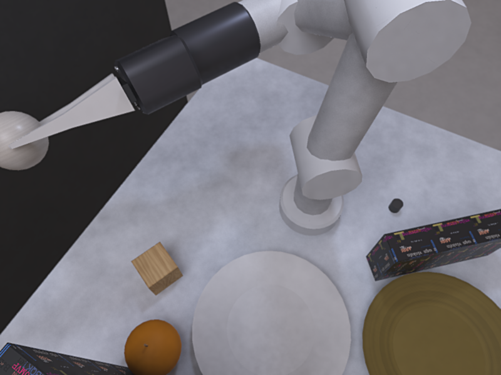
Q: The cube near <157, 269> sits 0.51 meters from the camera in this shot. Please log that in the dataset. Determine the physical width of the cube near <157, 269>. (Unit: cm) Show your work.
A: Depth = 51.0 cm (your figure)
Opposite edges: (142, 278), (171, 259)
Size in the image = √((171 - 142)² + (278 - 259)²) = 35 px
Focal length ≈ 380 px
Actual size = depth × size in the image / focal length = 51.0 × 35 / 380 = 4.7 cm
